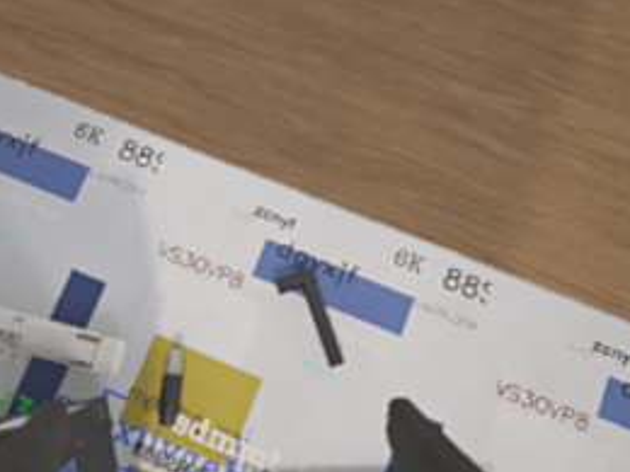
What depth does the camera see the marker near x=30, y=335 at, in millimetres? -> Roughly 216 mm.
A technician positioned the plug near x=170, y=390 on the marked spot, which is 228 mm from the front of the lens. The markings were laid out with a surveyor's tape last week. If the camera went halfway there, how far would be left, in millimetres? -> That would be 114 mm.
